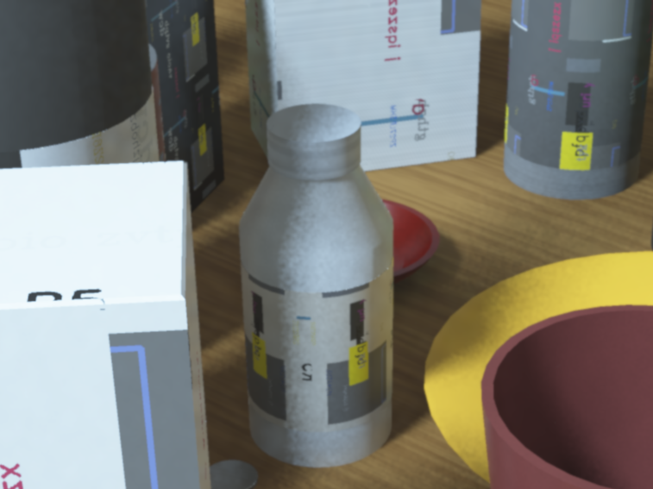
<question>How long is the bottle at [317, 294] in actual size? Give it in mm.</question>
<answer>124 mm</answer>
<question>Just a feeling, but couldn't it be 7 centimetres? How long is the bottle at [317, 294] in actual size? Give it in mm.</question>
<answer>124 mm</answer>
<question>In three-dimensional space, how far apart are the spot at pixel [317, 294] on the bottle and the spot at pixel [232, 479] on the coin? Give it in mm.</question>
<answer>74 mm</answer>
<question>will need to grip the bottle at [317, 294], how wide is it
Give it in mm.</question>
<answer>50 mm</answer>
